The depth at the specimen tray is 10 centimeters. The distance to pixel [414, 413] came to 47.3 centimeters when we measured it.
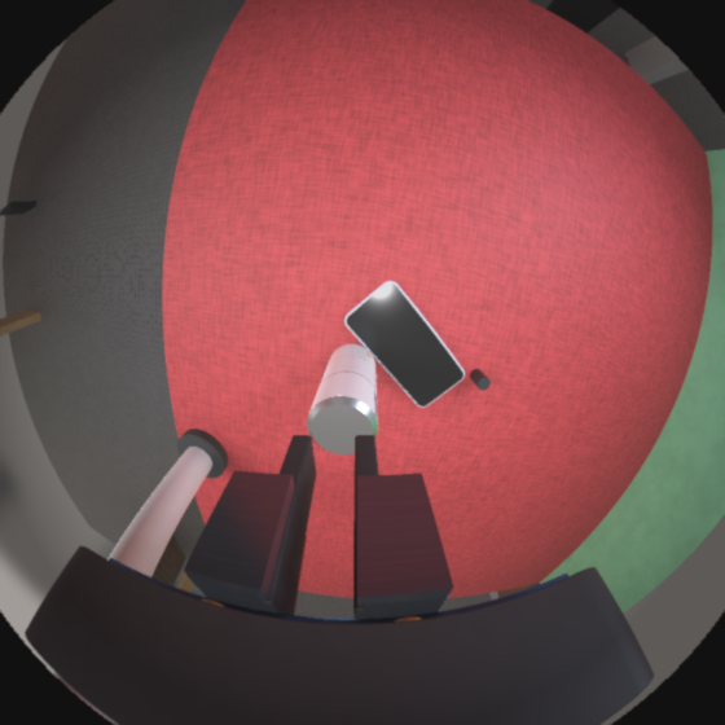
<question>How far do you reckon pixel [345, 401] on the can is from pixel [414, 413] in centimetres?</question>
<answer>approximately 24.6 centimeters</answer>
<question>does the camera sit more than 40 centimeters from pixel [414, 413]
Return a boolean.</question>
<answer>true</answer>
